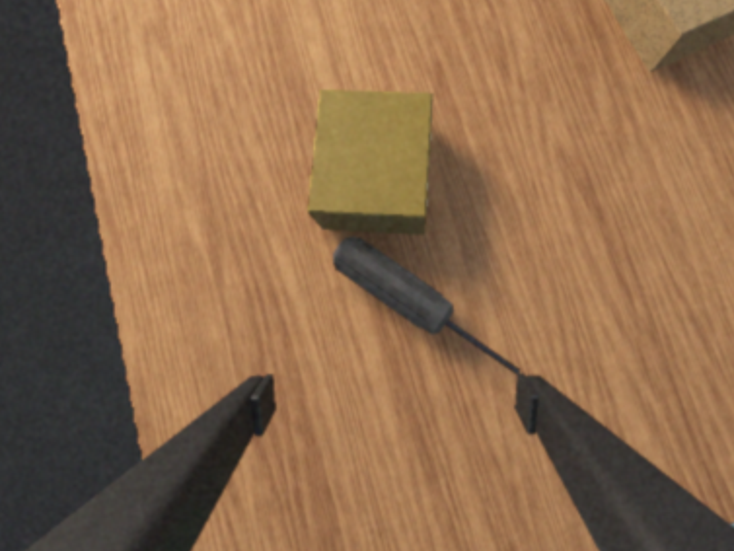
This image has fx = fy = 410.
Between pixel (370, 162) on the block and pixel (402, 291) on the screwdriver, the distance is 7.1 centimetres.
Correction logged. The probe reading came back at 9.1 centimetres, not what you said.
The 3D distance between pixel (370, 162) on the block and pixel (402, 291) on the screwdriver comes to 9.1 centimetres.
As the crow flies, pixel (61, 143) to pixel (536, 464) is 116 centimetres.
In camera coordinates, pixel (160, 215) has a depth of 34.8 centimetres.
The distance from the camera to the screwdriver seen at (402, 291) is 28.2 centimetres.
